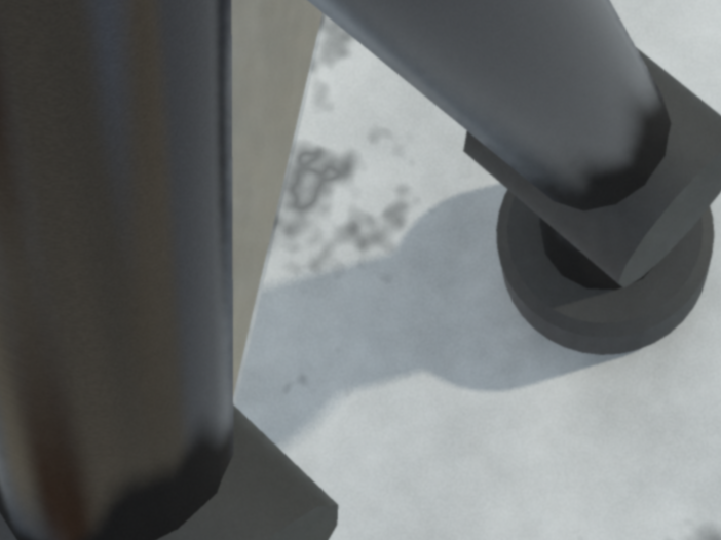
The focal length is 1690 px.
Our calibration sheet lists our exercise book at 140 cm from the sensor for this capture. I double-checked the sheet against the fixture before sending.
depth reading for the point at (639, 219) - 46 cm
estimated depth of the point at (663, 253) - 50 cm
